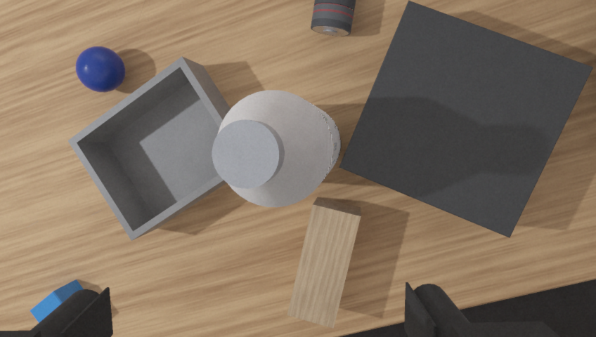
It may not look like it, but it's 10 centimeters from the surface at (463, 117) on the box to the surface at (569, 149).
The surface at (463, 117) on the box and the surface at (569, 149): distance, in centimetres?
10
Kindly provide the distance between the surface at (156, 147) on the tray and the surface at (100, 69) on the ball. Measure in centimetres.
7
